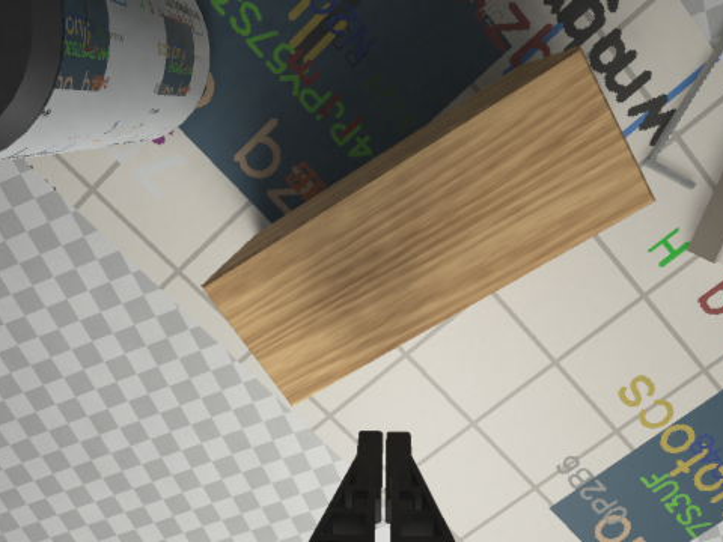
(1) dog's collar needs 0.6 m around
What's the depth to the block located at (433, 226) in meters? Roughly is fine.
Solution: 0.16
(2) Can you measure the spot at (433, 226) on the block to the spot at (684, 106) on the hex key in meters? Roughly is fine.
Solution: 0.13
